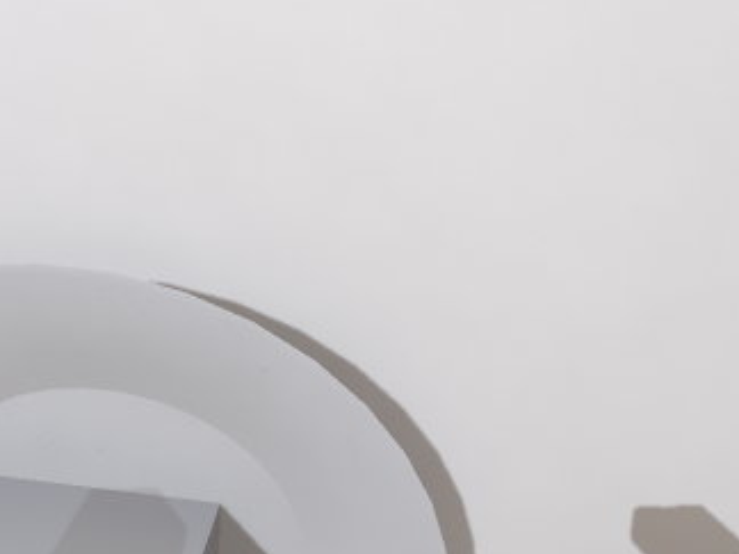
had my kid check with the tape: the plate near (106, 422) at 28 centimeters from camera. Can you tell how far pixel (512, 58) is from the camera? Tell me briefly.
The camera is separated from pixel (512, 58) by 23 centimeters.
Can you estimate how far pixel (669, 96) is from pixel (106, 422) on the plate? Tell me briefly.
From pixel (106, 422) on the plate to pixel (669, 96) it is 19 centimeters.
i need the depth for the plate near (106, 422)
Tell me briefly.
The camera sees the plate near (106, 422) at a depth of 28 centimeters.
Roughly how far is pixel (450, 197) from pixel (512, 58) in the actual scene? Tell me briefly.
In the real scene, pixel (450, 197) and pixel (512, 58) are separated by 4 centimeters, point to point.
